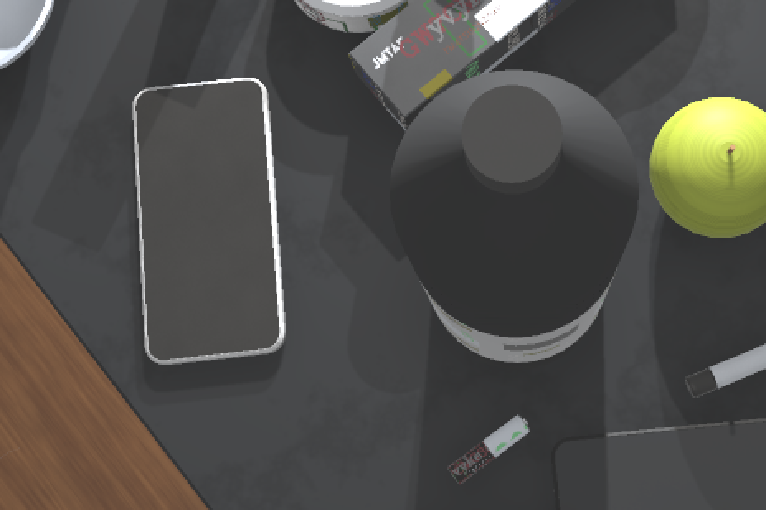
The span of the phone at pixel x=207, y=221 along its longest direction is 14.6 centimetres.
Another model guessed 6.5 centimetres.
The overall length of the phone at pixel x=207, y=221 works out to 14.6 centimetres.
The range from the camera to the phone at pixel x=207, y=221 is 70.7 centimetres.
